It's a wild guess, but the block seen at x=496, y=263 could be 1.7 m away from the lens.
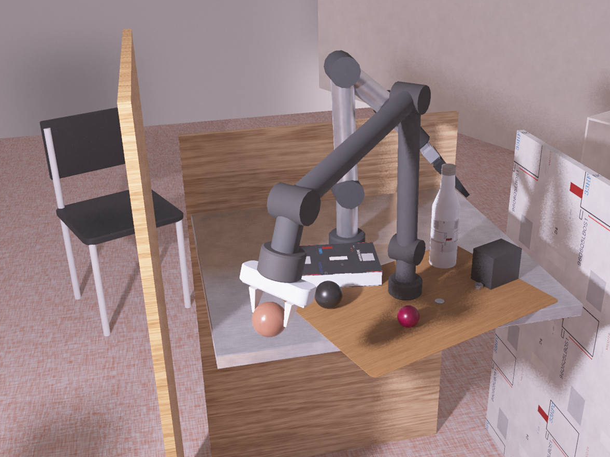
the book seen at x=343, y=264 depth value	1.539 m.
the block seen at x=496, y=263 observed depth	1.472 m.
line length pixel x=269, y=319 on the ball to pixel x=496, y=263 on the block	0.611 m.
